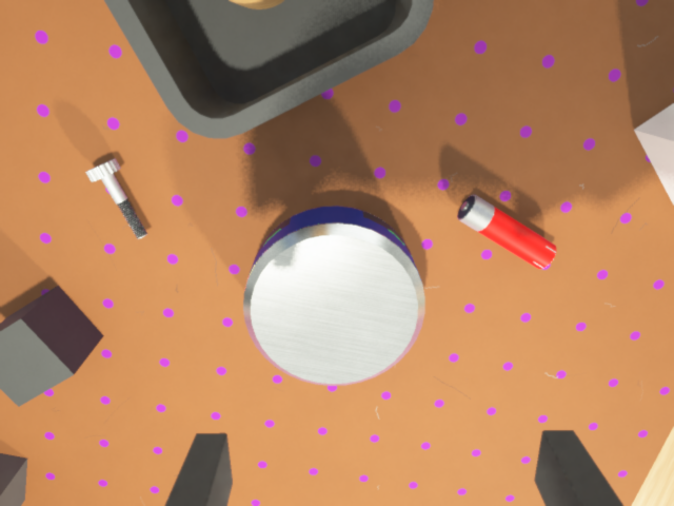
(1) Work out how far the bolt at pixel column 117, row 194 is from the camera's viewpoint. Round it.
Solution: ~10 in
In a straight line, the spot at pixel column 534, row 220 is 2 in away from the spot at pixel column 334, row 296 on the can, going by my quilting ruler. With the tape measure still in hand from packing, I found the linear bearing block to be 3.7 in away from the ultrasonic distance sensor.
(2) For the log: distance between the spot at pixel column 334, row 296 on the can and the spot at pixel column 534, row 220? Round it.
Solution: 2 in
